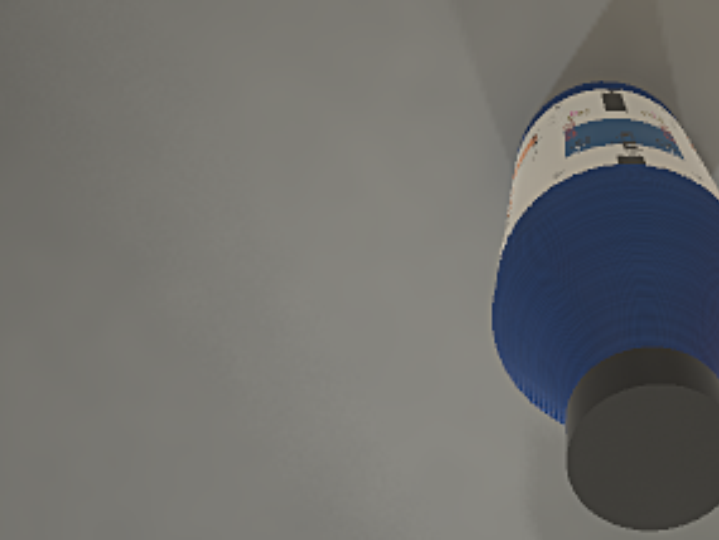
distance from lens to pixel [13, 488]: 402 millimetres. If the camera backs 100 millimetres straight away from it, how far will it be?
502 millimetres.
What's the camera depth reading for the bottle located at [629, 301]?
148 millimetres.
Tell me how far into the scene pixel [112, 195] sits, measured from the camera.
337 millimetres.
